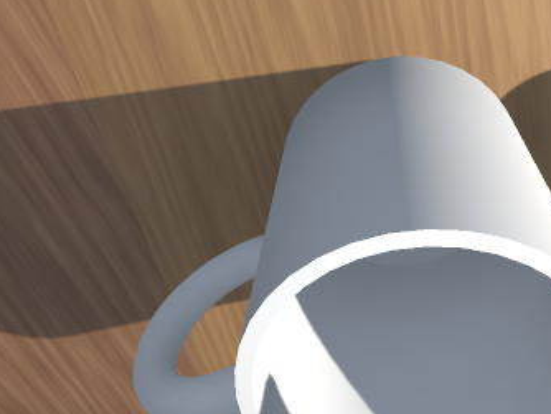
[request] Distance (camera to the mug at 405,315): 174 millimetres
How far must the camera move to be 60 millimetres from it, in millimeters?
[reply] 114 millimetres
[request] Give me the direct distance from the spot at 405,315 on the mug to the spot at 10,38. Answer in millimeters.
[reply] approximately 128 millimetres
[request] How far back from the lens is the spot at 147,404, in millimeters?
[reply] approximately 142 millimetres
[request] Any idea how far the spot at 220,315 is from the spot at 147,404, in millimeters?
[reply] approximately 75 millimetres
